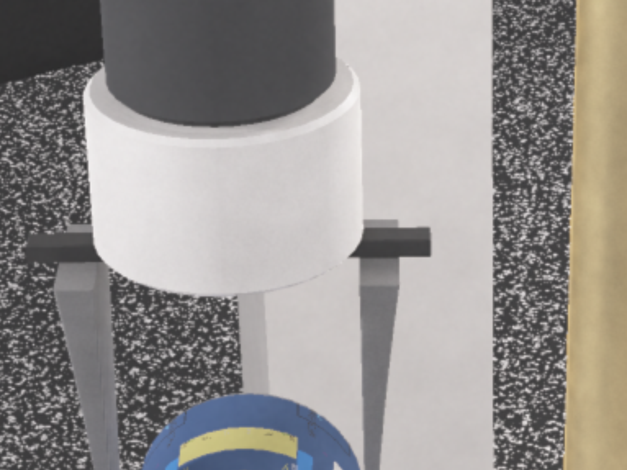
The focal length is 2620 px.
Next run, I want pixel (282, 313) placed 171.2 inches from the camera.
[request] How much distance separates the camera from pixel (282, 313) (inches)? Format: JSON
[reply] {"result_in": 95.2}
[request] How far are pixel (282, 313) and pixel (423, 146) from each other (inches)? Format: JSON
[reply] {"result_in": 8.2}
